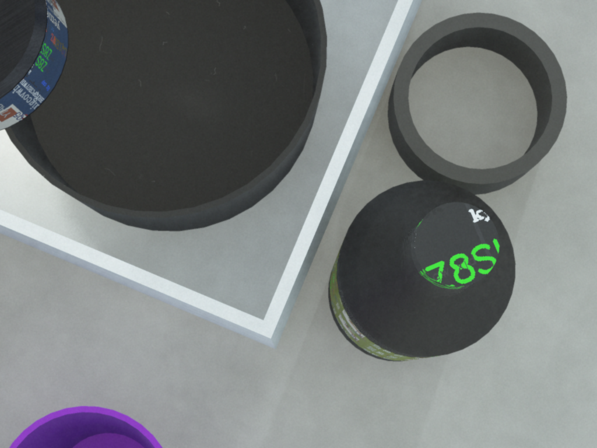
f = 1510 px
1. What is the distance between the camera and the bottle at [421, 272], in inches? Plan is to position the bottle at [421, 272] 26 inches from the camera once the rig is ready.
Approx. 21 inches.
